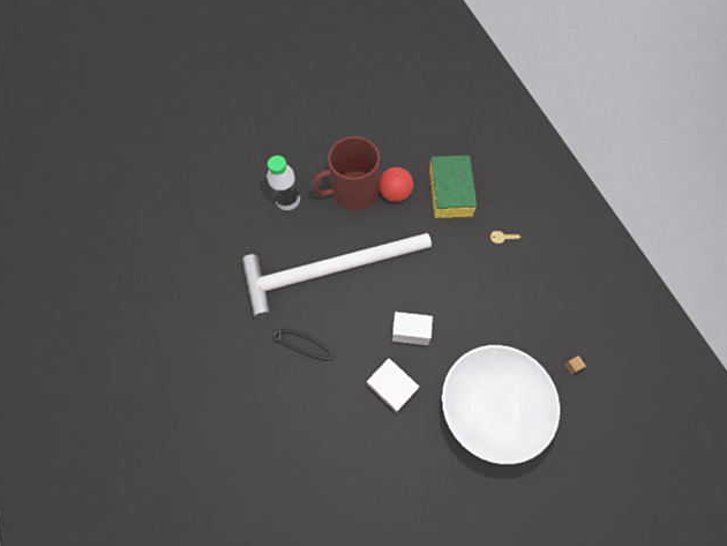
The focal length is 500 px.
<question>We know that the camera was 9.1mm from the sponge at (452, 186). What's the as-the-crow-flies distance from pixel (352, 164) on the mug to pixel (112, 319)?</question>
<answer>507mm</answer>
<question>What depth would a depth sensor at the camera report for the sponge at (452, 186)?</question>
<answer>9.1mm can't be right. It looks like about 899mm.</answer>
